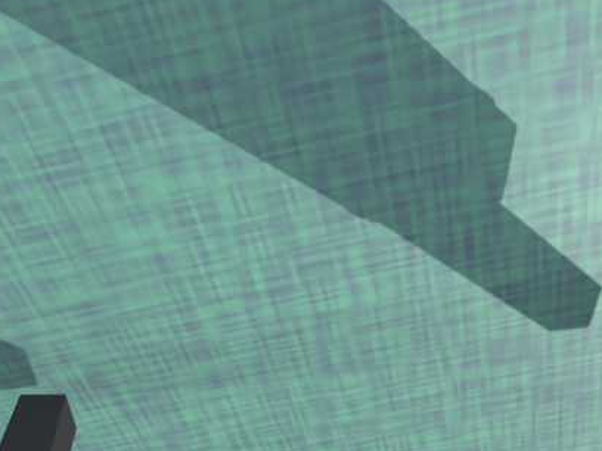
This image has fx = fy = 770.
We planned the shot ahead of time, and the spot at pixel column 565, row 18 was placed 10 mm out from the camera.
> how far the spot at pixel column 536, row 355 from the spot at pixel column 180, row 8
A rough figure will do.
approx 10 cm
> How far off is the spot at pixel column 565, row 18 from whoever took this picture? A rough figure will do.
About 10 cm, going by the photo. Is 10 mm a typo?
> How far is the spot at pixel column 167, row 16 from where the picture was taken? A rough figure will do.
Roughly 10 cm.
